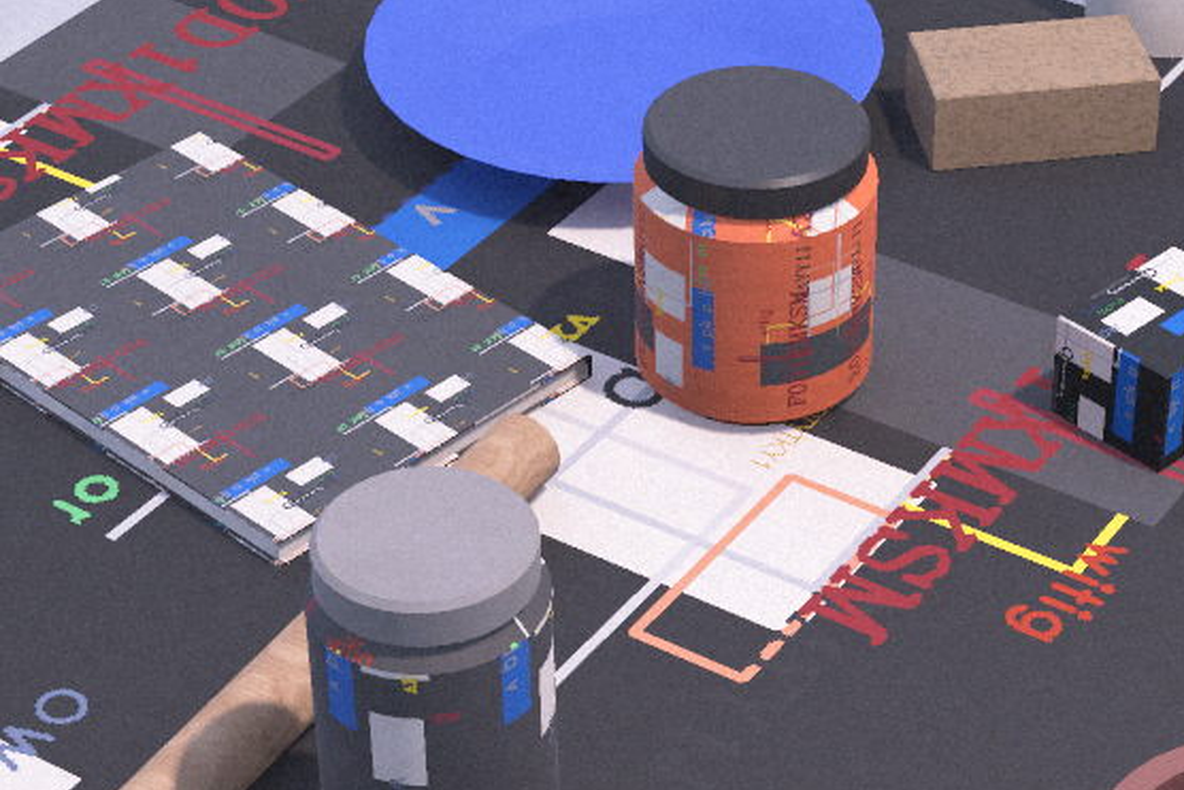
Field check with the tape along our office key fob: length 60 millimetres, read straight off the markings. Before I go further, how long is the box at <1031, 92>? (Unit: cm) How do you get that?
Distance from the camera ≈ 121.2 cm
Edges: (905, 103), (1160, 81)
Span in pixels = √((1160 − 905)² + (103 − 81)²) = 256 px
Focal length ≈ 3330 px
True span = distance from the camera × span in pixels / focal length = 121.2 × 256 / 3330 = 9.3 cm
